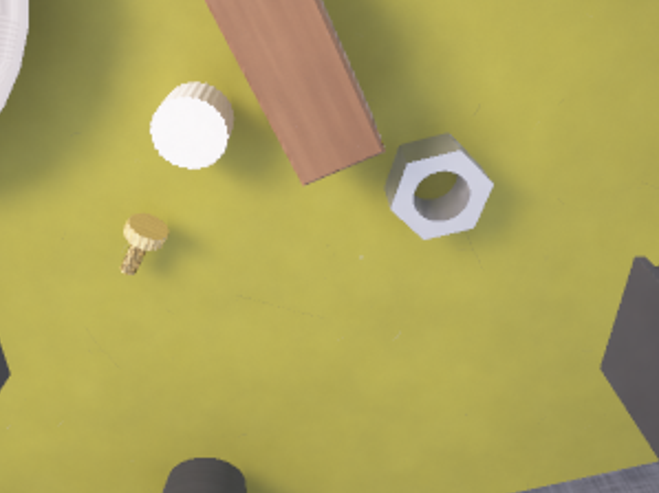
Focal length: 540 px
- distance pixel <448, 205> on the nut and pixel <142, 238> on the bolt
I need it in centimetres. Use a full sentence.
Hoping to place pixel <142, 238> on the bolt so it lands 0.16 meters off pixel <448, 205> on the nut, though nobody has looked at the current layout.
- The vector from pixel <448, 205> on the nut to pixel <142, 238> on the bolt has a length of 13.7 centimetres.
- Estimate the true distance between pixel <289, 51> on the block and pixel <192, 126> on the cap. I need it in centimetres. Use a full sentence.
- The direct distance between pixel <289, 51> on the block and pixel <192, 126> on the cap works out to 5.7 centimetres.
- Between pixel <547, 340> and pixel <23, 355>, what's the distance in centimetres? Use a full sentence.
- Taking depth into account, pixel <547, 340> and pixel <23, 355> are 28.2 centimetres apart.
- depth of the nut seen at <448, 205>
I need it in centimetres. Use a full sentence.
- Seen from the camera, the nut seen at <448, 205> lies at a depth of 24.3 centimetres.
